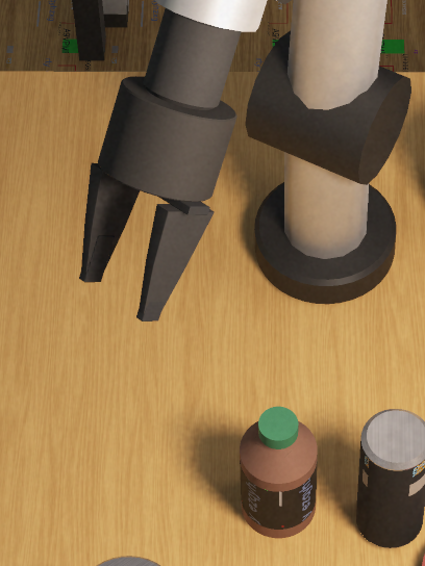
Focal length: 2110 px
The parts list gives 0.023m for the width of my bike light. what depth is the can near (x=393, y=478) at The camera is 1.56m from the can near (x=393, y=478).
